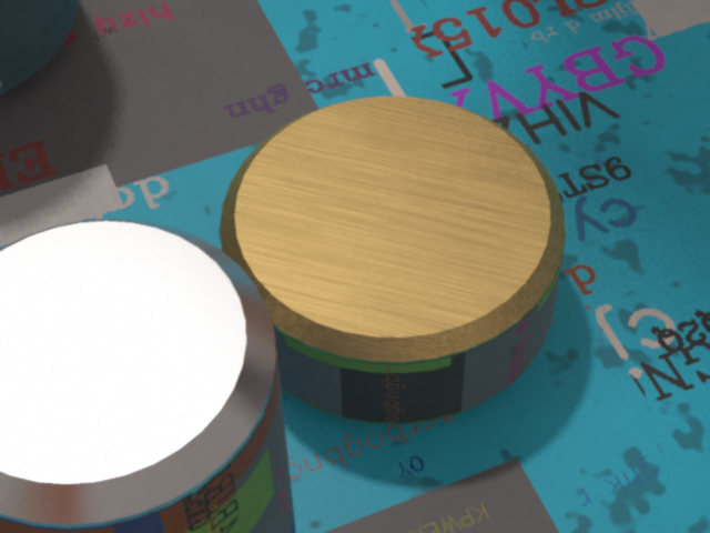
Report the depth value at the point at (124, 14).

44.2 centimetres

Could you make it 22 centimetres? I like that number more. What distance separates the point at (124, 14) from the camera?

44.2 centimetres

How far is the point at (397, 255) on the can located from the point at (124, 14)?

15.4 centimetres

